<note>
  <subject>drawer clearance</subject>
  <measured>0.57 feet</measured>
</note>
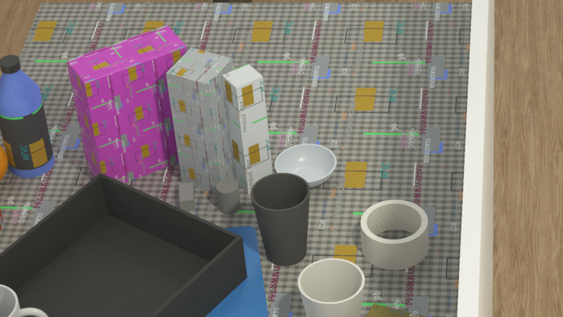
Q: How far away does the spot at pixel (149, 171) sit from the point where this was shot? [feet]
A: 8 feet
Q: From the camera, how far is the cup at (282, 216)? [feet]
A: 7 feet
